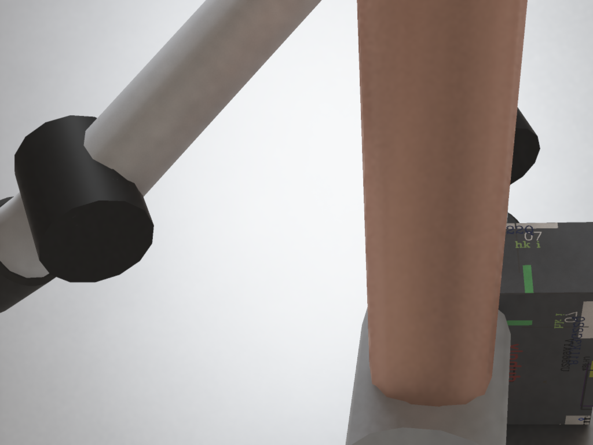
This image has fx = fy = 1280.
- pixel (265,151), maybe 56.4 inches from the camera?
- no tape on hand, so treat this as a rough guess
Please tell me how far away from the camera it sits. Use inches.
48 inches.
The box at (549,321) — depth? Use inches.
35.4 inches.
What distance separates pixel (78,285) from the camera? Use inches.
44.4 inches.
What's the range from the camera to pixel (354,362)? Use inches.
41.5 inches.
